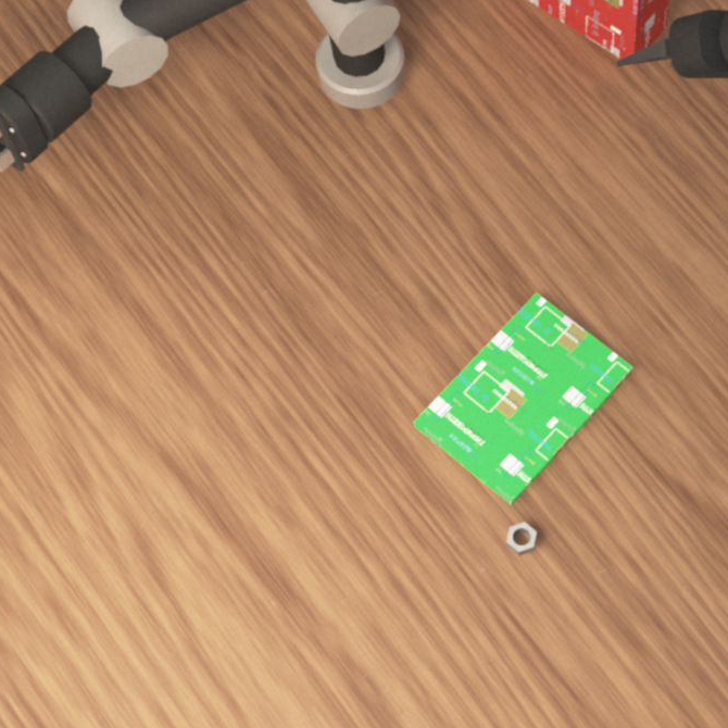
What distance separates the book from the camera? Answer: 1.74 m
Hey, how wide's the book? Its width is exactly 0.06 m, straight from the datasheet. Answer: 0.06 m
